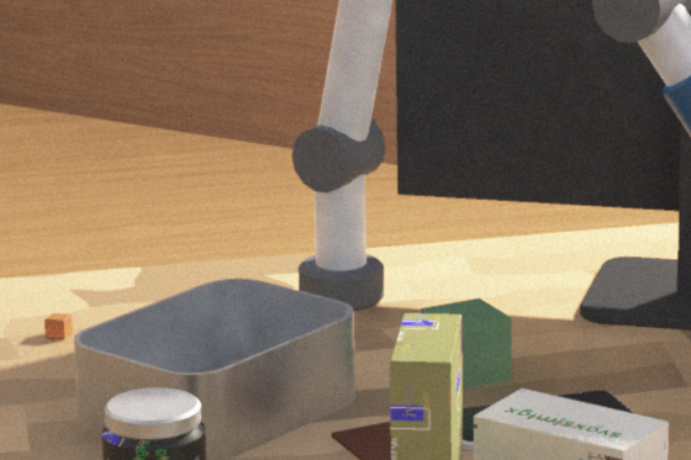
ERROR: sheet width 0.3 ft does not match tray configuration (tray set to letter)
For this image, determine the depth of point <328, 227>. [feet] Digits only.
7.7

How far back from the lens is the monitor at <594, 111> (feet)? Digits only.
7.7

